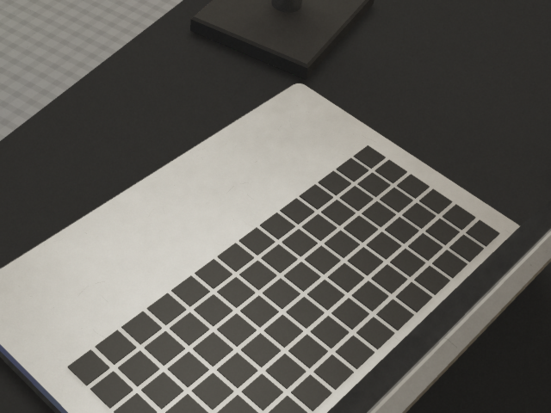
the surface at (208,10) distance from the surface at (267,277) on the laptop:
271 millimetres.
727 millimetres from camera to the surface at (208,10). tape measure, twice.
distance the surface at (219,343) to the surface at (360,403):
177 millimetres.
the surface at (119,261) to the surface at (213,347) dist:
84 millimetres.
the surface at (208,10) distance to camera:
727 millimetres.
